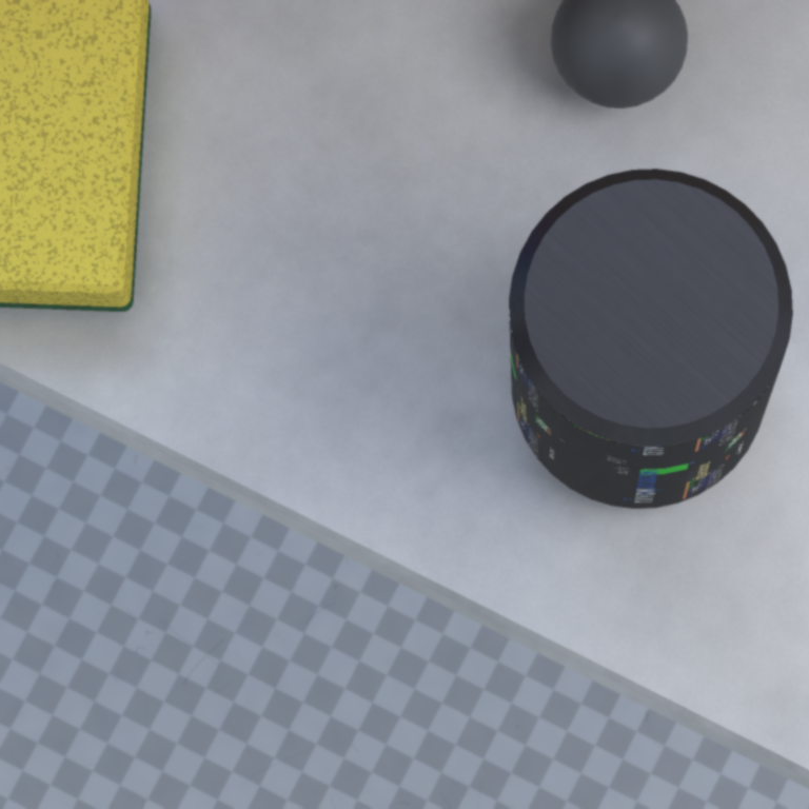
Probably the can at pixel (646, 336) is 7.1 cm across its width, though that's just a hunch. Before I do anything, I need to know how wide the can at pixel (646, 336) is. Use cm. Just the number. 7.2
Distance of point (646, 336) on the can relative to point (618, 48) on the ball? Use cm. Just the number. 12.2
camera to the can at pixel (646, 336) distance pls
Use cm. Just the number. 90.4
